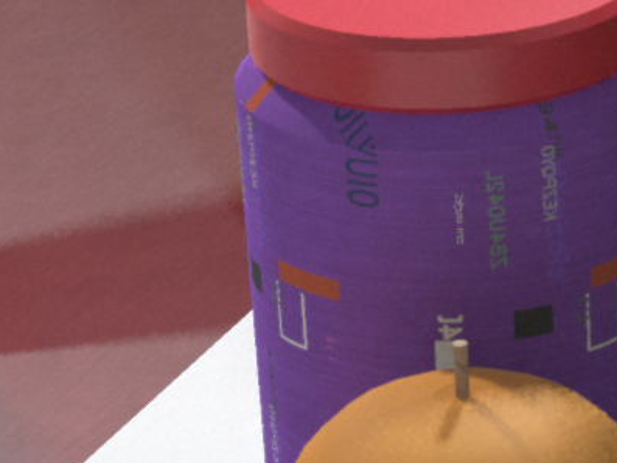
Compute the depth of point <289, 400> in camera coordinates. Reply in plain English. The depth is 58.6 cm.
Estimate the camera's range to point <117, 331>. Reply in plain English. Point <117, 331> sits about 252.7 cm away.
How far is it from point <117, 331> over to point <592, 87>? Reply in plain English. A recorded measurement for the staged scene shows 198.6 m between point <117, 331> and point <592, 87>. That 198.6 m doesn't fit this picture. I'd estimate 198.6 cm.
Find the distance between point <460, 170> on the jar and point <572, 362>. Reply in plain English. The distance is about 4.7 cm.
